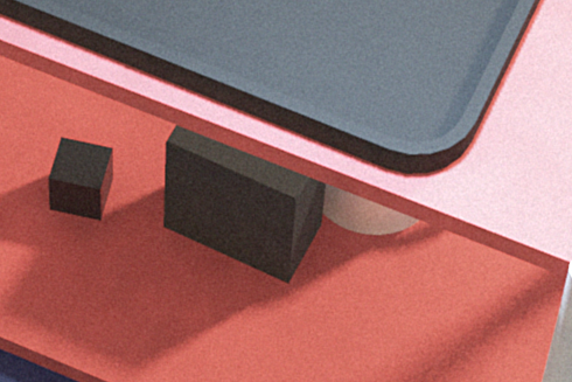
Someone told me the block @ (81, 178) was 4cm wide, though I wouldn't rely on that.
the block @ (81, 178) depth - 161cm.
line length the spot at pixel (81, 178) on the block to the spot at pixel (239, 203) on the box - 9cm.
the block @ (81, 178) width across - 3cm.
